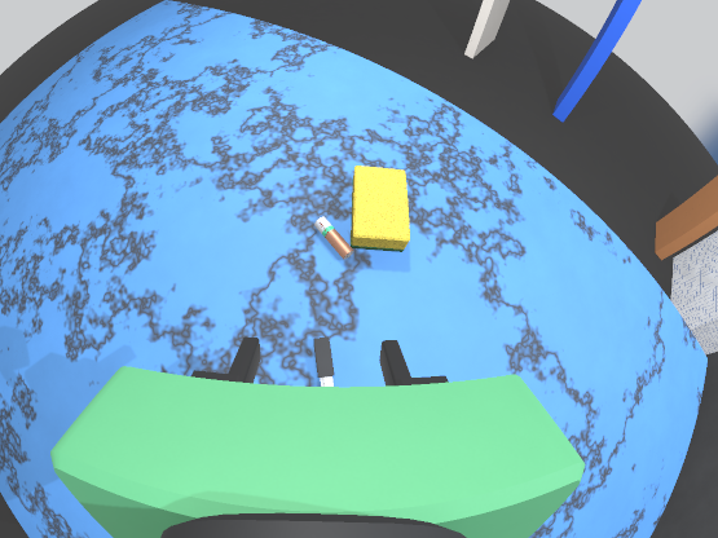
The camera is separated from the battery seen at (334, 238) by 32.1 centimeters.
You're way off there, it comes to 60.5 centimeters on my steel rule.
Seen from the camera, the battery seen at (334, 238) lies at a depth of 60.5 centimeters.
